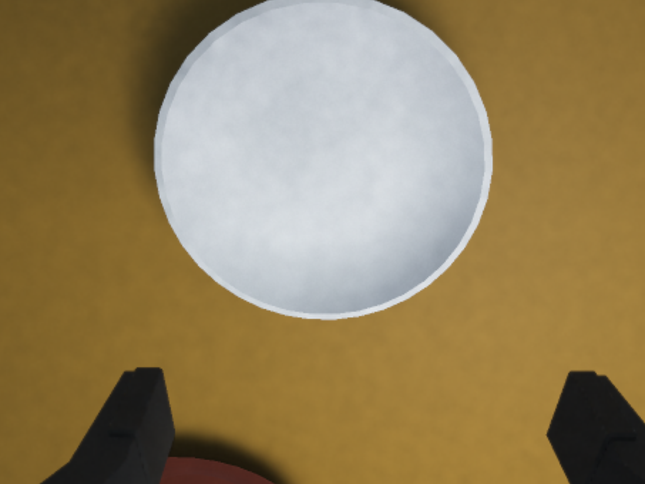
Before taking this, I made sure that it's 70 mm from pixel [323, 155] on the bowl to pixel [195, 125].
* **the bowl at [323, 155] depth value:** 286 mm
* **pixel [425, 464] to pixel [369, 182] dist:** 254 mm
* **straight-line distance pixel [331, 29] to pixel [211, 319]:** 200 mm
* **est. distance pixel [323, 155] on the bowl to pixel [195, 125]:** 70 mm
